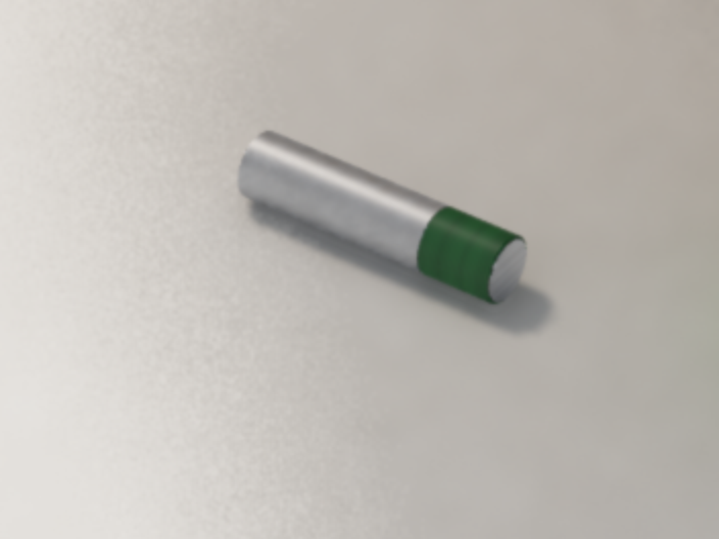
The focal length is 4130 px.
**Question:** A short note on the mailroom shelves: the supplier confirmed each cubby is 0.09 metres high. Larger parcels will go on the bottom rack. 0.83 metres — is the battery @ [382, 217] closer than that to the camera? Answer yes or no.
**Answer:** yes

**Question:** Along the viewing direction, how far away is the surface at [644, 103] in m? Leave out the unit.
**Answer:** 0.63

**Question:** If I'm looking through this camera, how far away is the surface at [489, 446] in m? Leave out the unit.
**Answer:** 0.56

